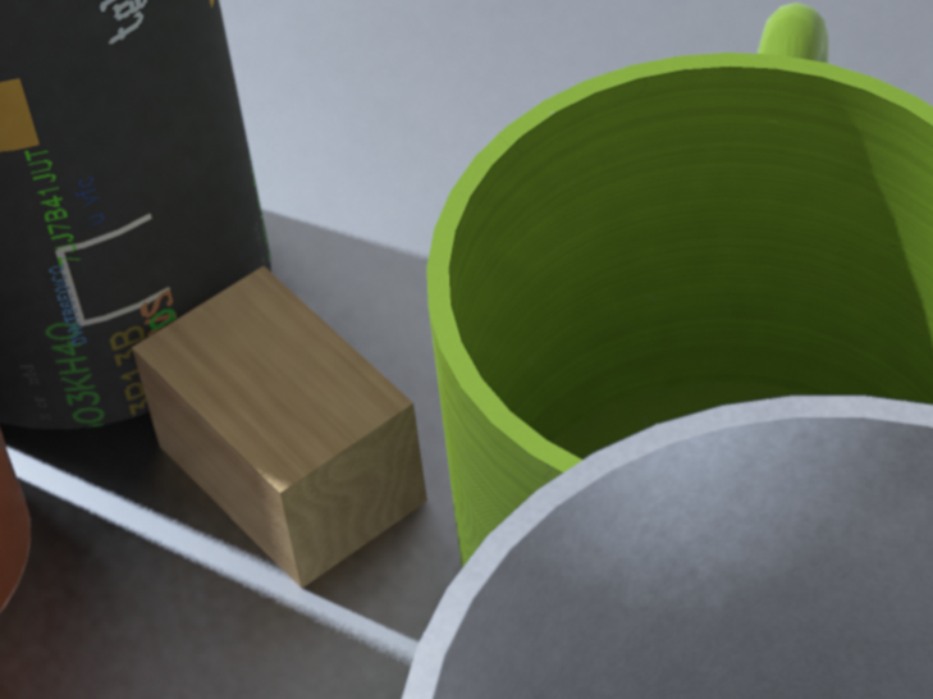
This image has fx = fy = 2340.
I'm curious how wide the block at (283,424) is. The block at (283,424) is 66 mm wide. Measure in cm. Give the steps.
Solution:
Physical size = 6.6 cm (given)
There's nothing to calculate: the width is 6.6 cm.
